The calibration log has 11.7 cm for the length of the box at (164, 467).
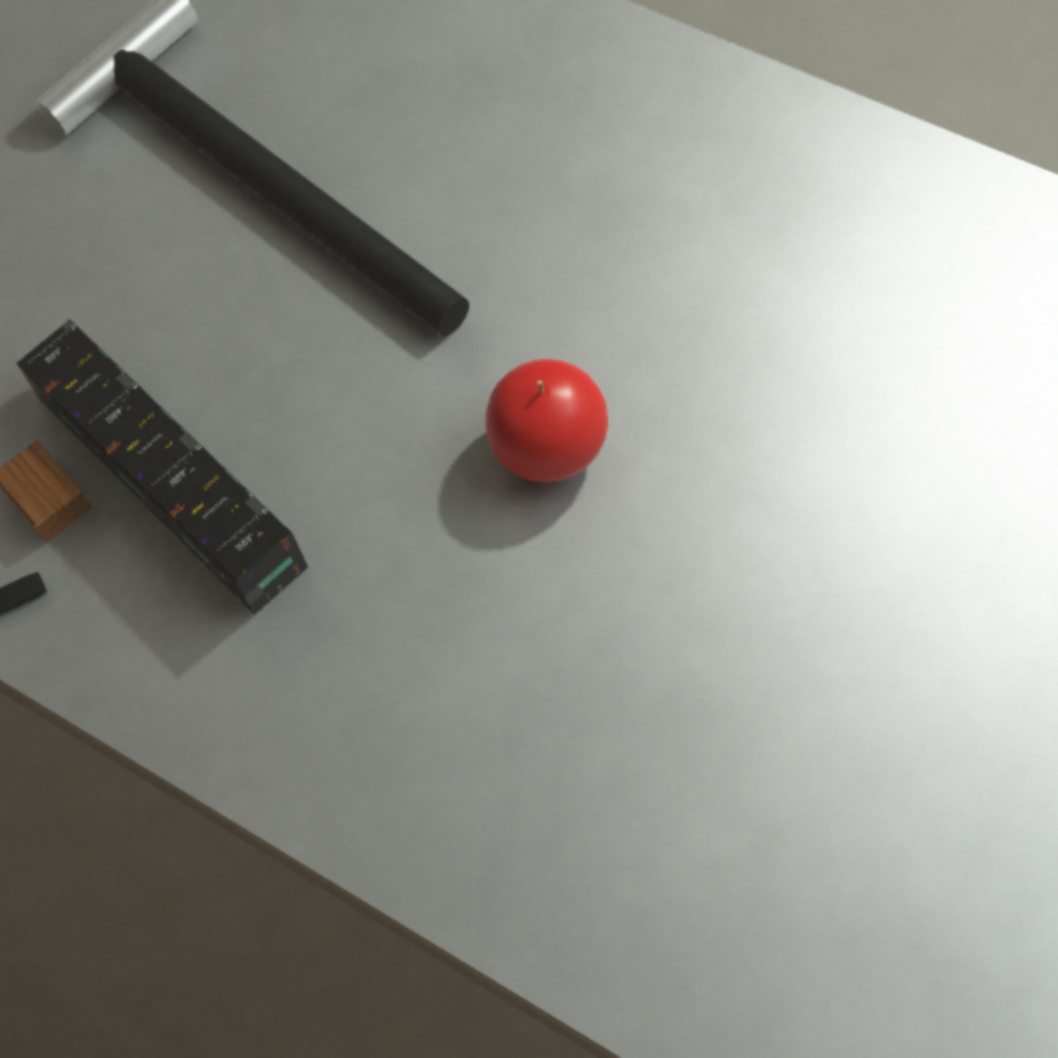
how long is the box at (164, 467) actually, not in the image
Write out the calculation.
True size = 11.7 cm (given)
So the length is 11.7 cm.
